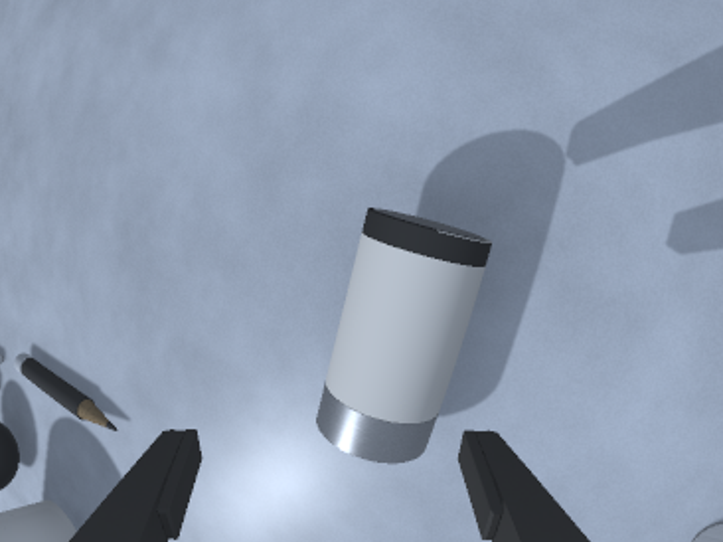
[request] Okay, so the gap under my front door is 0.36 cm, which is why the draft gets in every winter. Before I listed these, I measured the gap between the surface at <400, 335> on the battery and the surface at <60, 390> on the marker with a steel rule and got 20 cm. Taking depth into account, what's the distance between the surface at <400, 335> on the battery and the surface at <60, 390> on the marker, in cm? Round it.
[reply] 20 cm
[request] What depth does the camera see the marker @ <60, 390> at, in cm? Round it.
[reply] approx. 21 cm
